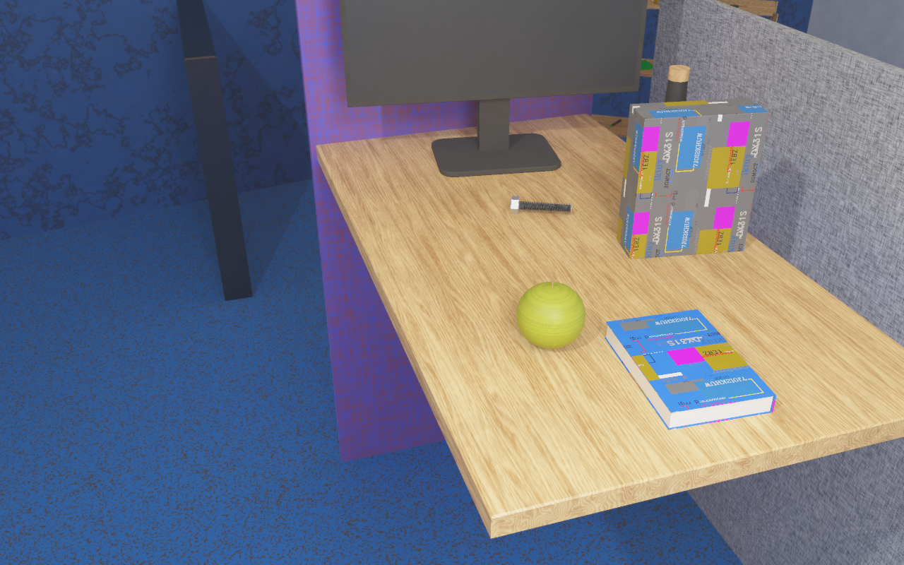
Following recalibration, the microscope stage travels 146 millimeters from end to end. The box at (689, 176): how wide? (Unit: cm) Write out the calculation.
Depth ~ 118.7 cm
Edges: (624, 172), (755, 185)
Apparent size = sqrt((755 - 624)**2 + (185 - 172)**2) = 132 px
Focal length ~ 850 px
True size = depth * apparent size / focal length = 118.7 * 132 / 850 = 18.4 cm
